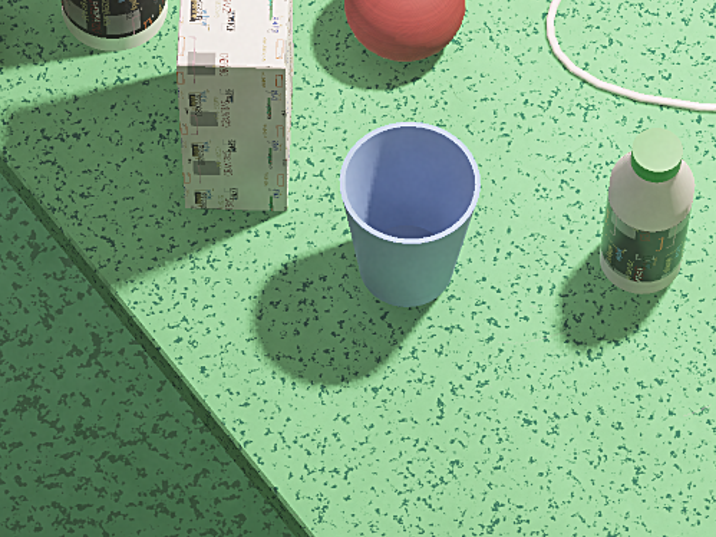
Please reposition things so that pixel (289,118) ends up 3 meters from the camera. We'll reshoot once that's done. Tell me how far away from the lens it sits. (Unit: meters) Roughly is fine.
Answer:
2.2
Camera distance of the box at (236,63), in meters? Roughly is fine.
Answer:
2.1
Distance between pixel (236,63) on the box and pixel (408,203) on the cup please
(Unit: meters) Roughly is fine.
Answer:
0.2
